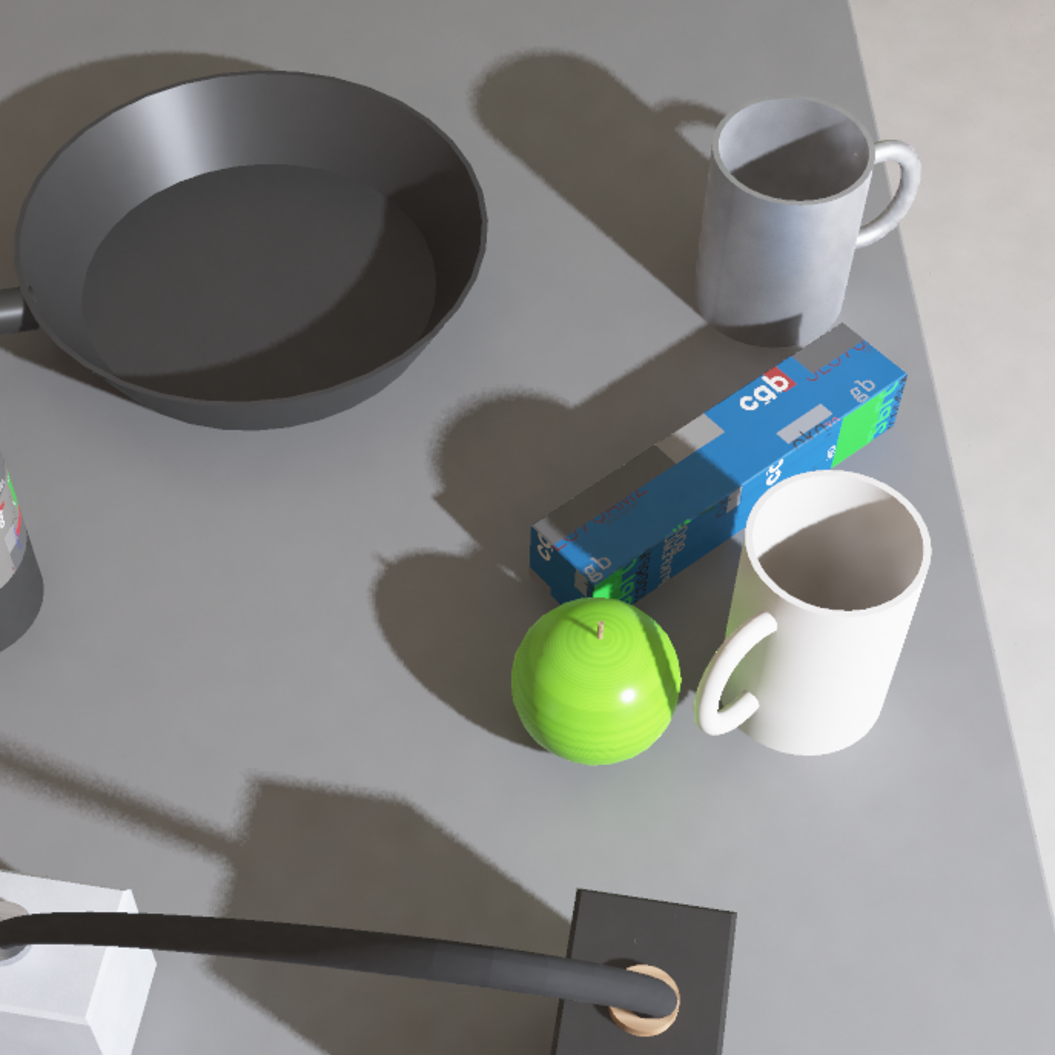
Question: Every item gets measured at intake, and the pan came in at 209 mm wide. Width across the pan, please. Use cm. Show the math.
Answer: Real span ~ 20.9 cm, as given
So the width is 20.9 cm.
